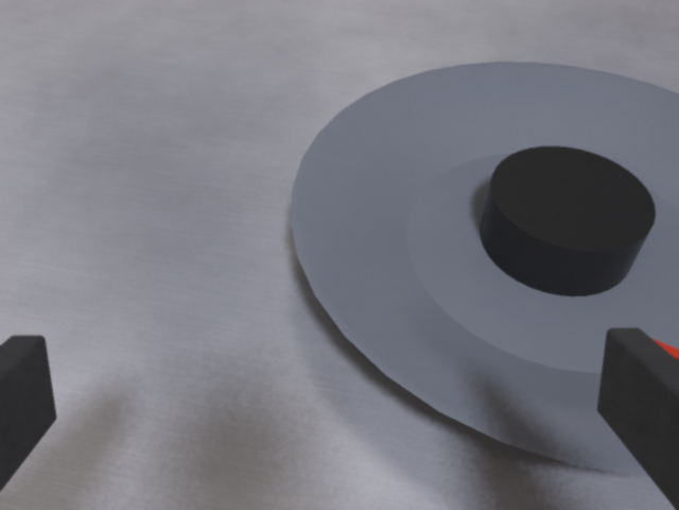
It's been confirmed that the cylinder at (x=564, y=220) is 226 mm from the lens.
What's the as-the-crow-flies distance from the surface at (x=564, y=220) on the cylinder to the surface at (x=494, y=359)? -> 58 mm
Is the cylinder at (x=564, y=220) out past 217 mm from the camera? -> yes
